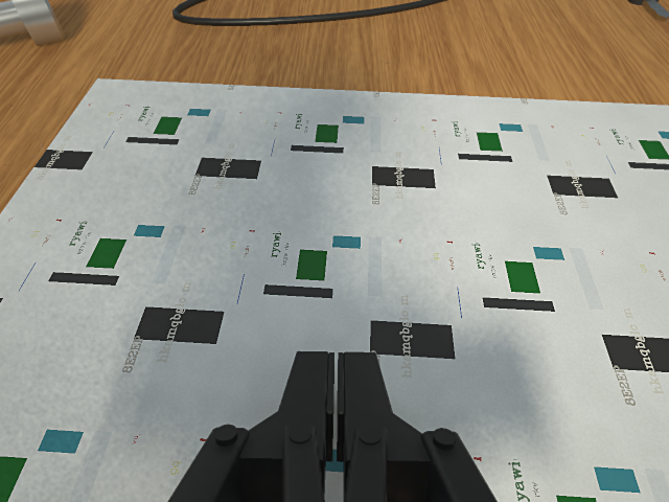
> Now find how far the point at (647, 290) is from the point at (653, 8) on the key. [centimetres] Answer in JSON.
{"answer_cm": 23.3}
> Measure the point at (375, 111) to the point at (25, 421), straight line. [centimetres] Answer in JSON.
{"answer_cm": 18.2}
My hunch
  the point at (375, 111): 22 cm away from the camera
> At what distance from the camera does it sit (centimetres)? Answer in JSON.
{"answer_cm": 21.1}
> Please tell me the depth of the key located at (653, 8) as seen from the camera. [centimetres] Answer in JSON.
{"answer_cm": 27.6}
